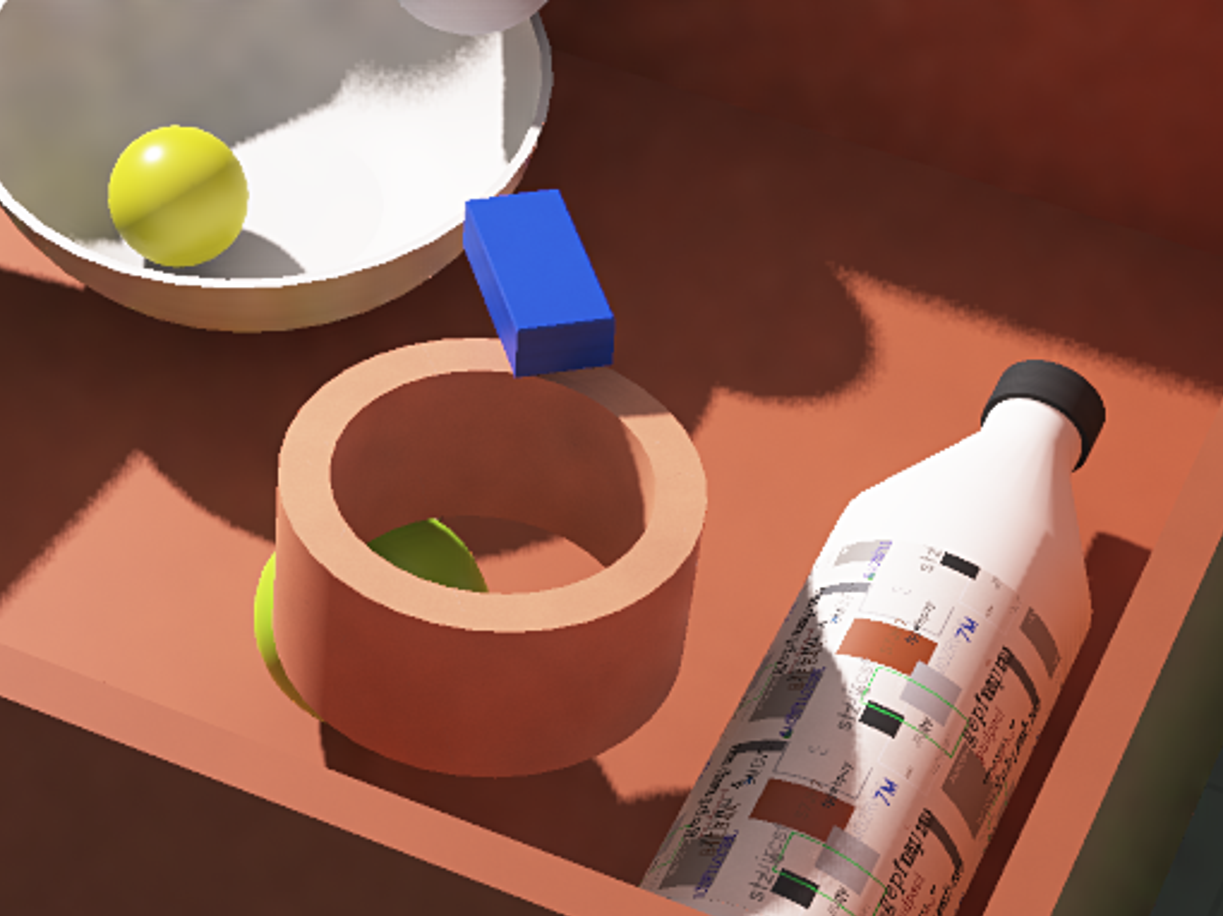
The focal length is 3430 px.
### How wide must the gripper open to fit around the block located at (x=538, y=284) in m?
It measures about 0.026 metres.

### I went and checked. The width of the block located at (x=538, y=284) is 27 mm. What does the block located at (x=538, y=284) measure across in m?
The answer is 0.027 metres.

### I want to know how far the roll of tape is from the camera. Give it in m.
The camera is 0.785 metres from the roll of tape.

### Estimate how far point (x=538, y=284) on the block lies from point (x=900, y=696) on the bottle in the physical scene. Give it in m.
It comes to 0.135 metres.

